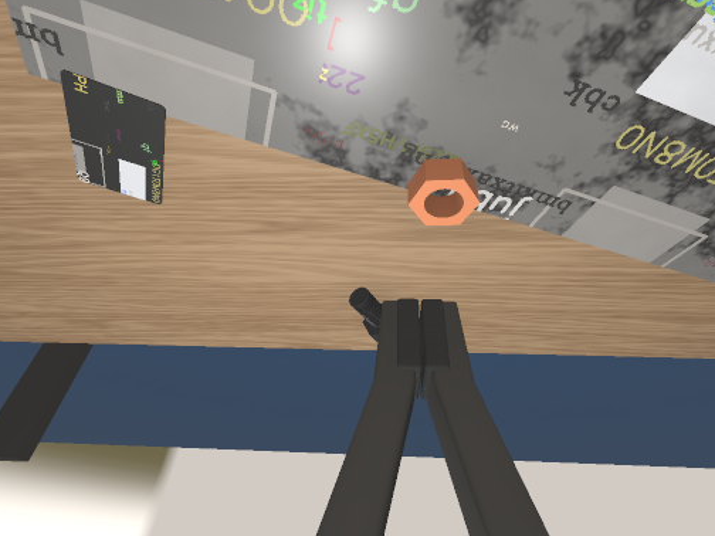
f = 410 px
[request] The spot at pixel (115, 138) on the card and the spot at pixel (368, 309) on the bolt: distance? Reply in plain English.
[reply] Straight-line distance, the spot at pixel (115, 138) on the card to the spot at pixel (368, 309) on the bolt: 21.6 cm.
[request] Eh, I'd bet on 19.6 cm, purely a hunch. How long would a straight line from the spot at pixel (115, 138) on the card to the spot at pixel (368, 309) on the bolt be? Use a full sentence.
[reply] Measured in 3D, the distance from the spot at pixel (115, 138) on the card to the spot at pixel (368, 309) on the bolt is 21.6 cm.
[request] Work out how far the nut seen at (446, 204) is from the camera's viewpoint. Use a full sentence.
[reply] The depth of the nut seen at (446, 204) is 26.6 cm.
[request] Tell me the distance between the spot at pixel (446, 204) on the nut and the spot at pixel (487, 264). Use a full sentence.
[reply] A string stretched from the spot at pixel (446, 204) on the nut to the spot at pixel (487, 264) would measure 8.5 cm.
